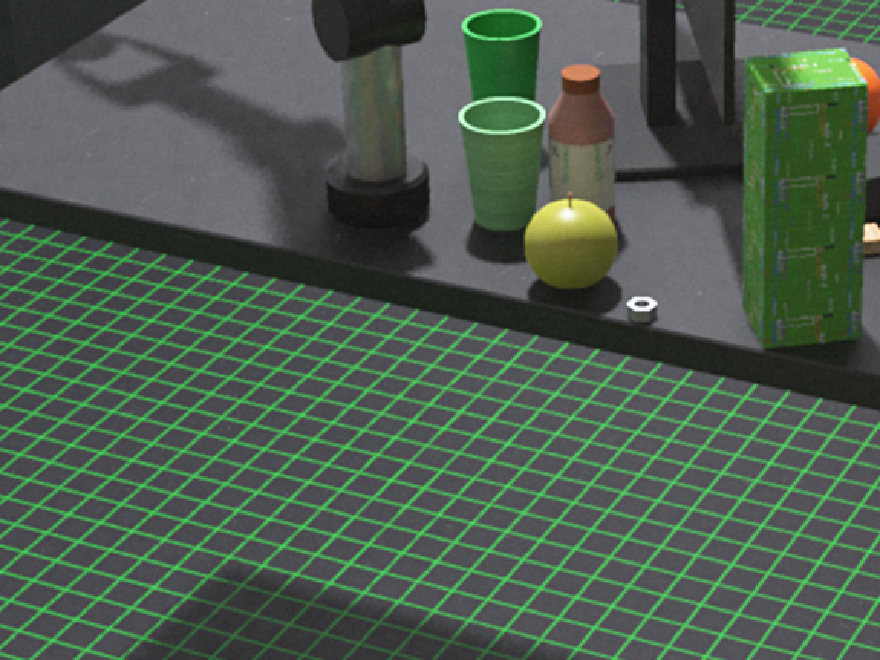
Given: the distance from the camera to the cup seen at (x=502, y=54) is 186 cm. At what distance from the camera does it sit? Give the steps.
Depth ≈ 186.0 cm (as stated)
So the depth is 186.0 cm.
